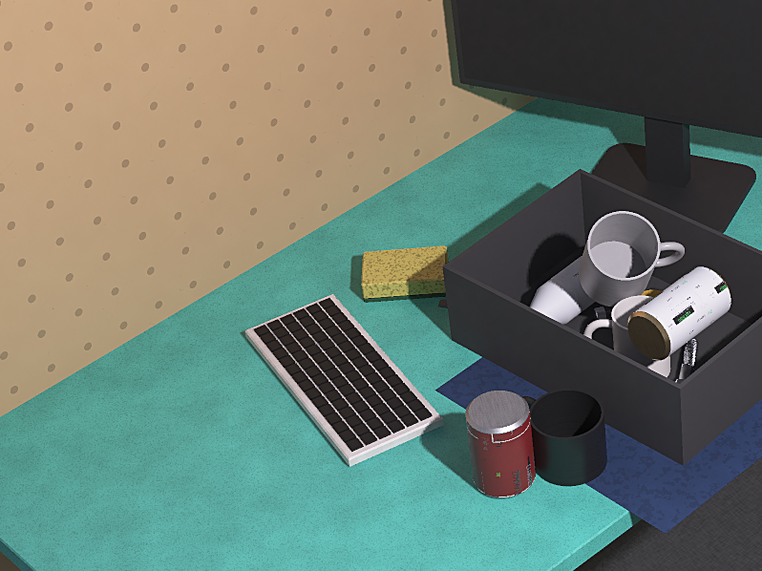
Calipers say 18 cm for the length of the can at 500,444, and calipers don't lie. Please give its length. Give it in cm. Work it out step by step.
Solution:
Physical size = 18.0 cm (given)
Answer: 18.0 cm
